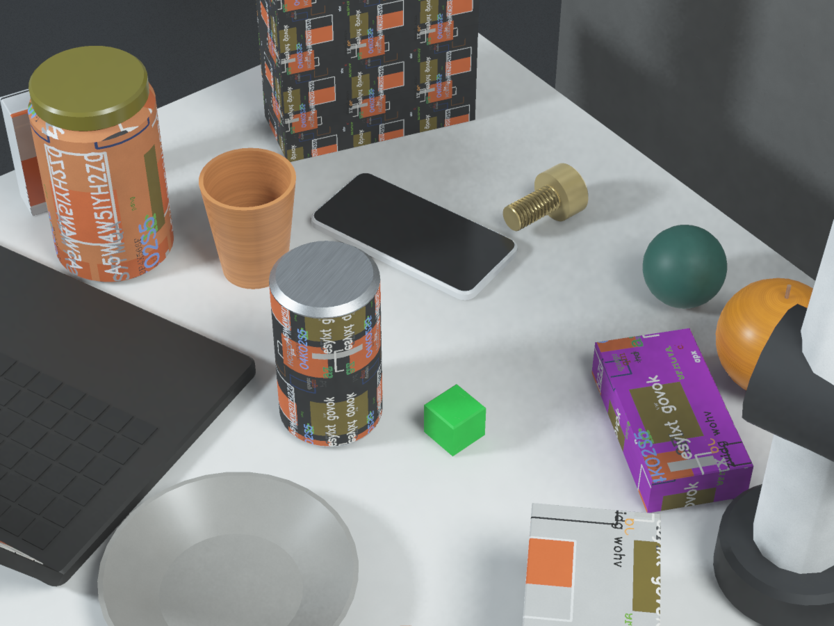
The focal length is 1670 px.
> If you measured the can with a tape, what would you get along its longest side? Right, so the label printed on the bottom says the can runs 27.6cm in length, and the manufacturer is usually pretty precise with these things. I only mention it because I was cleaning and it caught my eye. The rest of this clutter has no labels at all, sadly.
27.6cm
